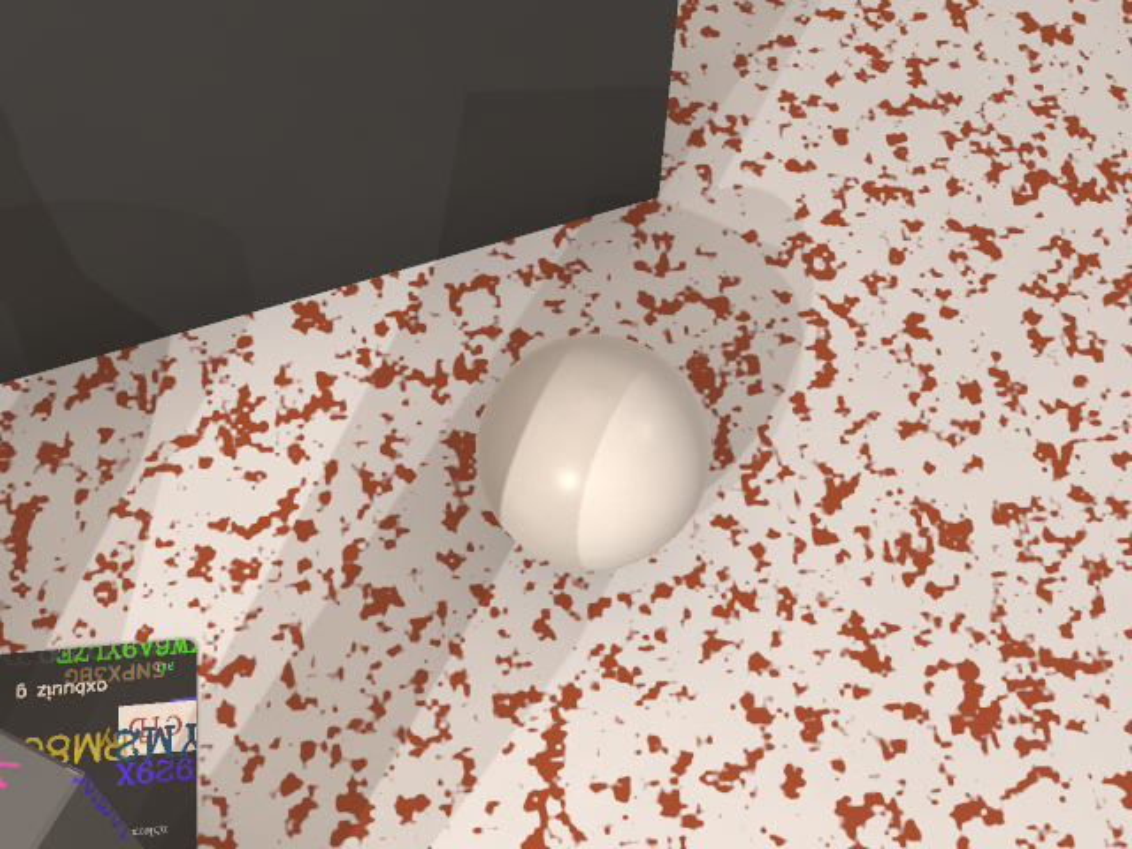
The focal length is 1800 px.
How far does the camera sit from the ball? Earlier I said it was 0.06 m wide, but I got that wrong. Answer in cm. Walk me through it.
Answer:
Actual size ≈ 5.5 cm
Opposite edges: (476, 451), (710, 451)
Size in pixels = 710 − 476 = 234 px
Distance = focal length × actual size / size in pixels = 1800 × 5.5 / 234 = 42.3 cm
